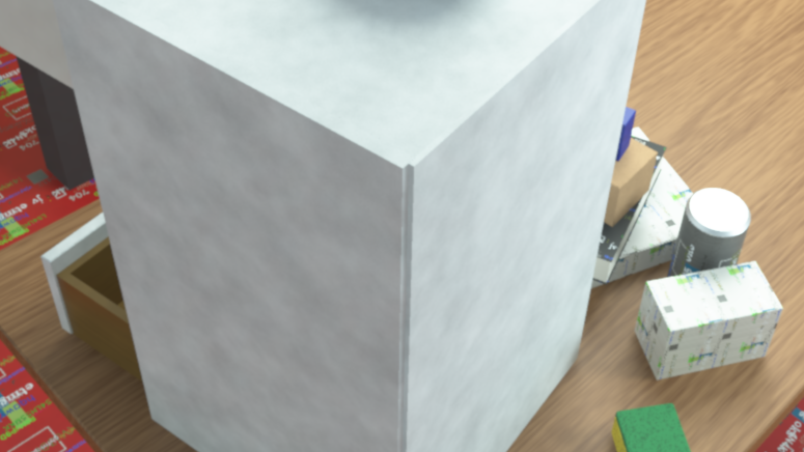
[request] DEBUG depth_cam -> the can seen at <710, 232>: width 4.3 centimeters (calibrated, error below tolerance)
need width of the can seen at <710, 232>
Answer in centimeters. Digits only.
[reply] 4.3
